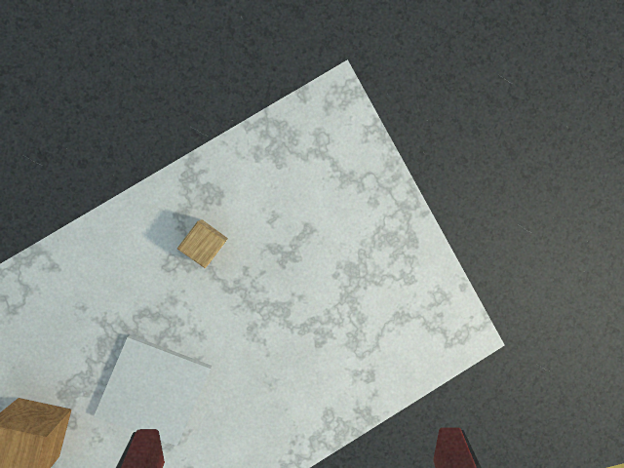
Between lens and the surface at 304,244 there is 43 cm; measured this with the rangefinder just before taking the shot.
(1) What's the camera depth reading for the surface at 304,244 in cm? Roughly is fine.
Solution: 43 cm
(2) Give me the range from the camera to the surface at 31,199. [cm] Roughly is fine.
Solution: ~40 cm
